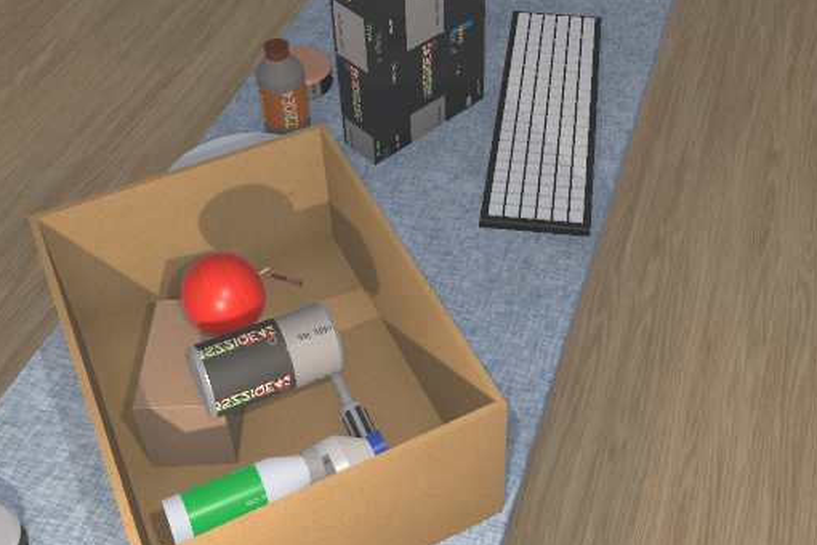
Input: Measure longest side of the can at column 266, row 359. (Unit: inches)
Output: about 4.8 inches
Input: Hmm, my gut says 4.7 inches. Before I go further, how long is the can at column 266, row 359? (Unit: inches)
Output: about 4.8 inches
